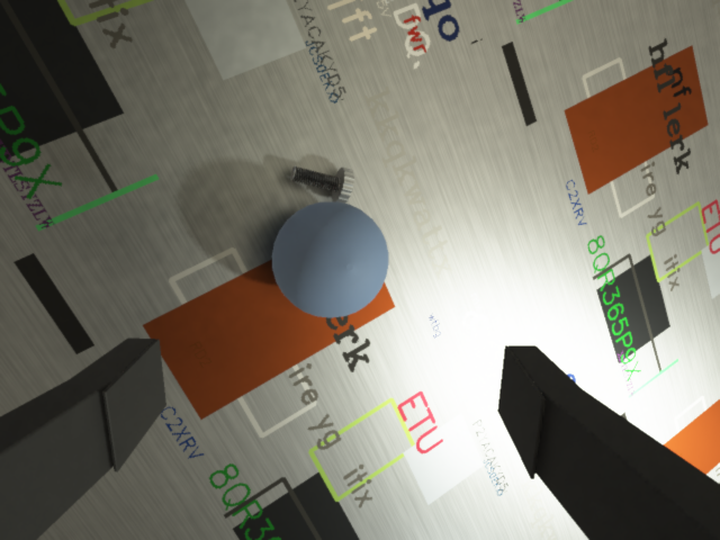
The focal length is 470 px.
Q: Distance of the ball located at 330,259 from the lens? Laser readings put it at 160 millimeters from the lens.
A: 160 millimeters from the camera.
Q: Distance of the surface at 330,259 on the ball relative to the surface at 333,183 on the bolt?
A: 45 millimeters
